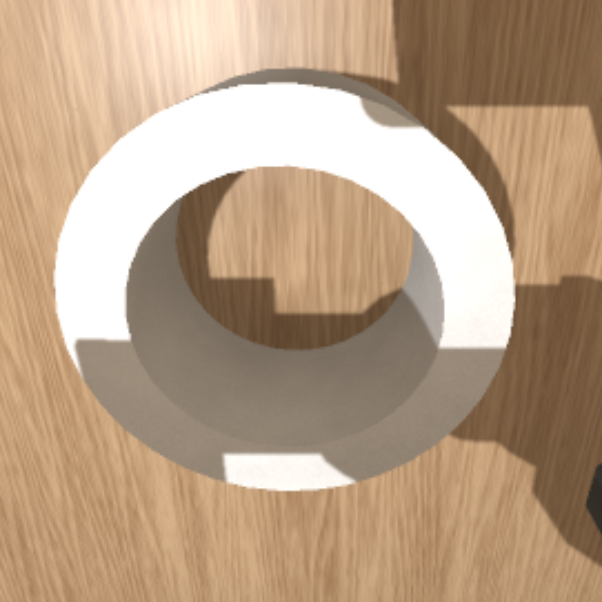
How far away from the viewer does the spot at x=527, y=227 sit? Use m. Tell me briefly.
0.164 meters from the camera.
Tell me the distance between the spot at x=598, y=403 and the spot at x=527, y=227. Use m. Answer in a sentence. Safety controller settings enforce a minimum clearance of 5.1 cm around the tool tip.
It comes to 0.078 meters.
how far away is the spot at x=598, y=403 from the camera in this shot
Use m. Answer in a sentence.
That's 0.194 meters.
